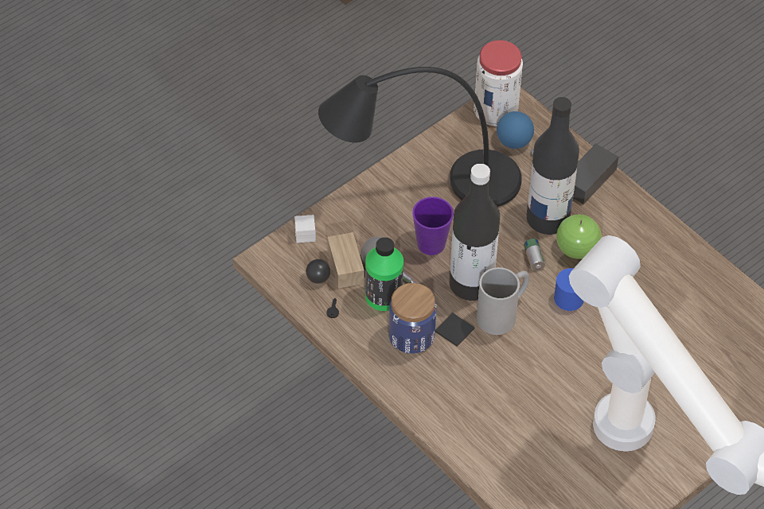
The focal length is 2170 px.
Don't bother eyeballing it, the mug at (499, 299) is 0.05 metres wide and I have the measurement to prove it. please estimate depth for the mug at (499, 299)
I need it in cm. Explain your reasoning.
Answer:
Physical size = 5.0 cm (given)
Edge pixels: (478, 298), (516, 303)
Apparent size = sqrt((516 - 478)^2 + (303 - 298)^2) = 38 px
Depth = focal length * physical size / apparent size = 2170 * 5.0 / 38 = 285.5 cm
